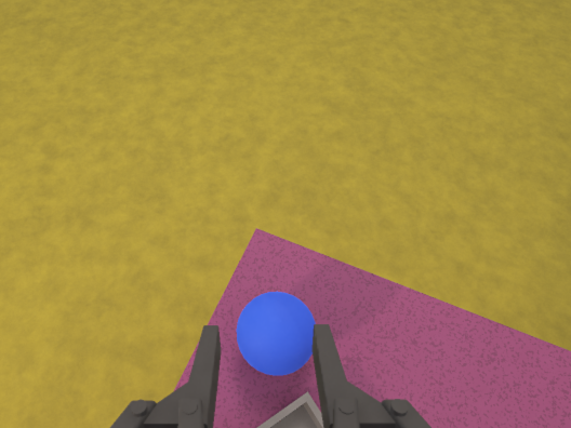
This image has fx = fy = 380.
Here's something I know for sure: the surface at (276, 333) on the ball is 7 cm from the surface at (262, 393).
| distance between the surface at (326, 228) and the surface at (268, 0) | 120 cm. |
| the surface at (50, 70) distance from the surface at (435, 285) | 153 cm. |
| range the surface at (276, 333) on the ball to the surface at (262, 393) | 7 cm. |
